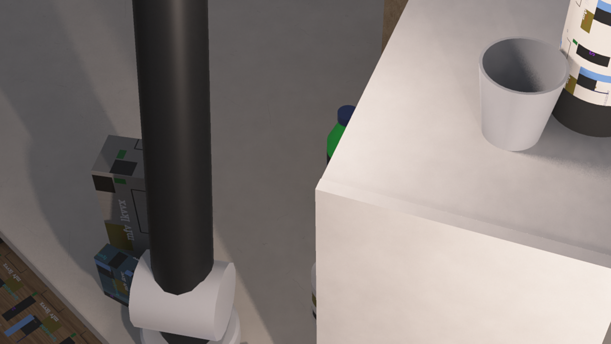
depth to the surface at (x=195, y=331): 1.14 m
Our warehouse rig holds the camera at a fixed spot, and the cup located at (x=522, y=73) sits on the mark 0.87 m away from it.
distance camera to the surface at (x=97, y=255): 1.24 m
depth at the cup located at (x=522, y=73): 0.87 m
